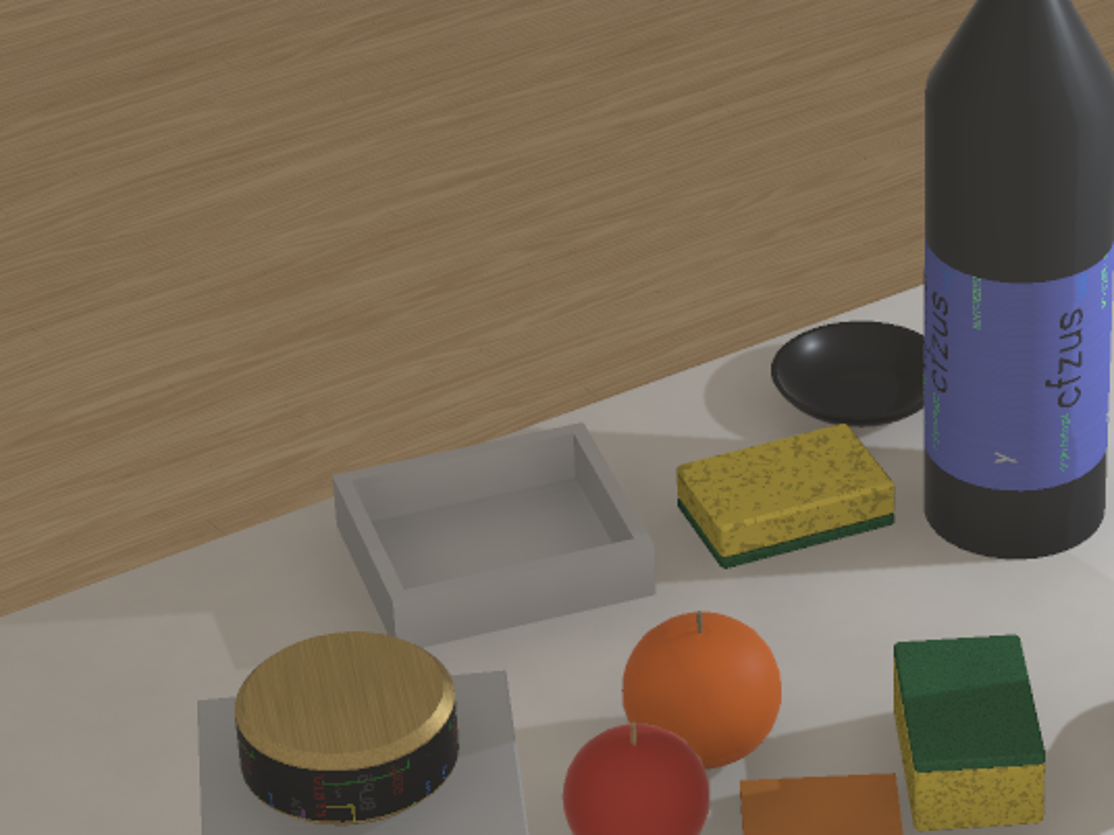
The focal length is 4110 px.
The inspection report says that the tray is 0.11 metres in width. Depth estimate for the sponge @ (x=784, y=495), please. 1.64 metres
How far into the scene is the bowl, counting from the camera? 1.74 metres
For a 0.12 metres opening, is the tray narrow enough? yes
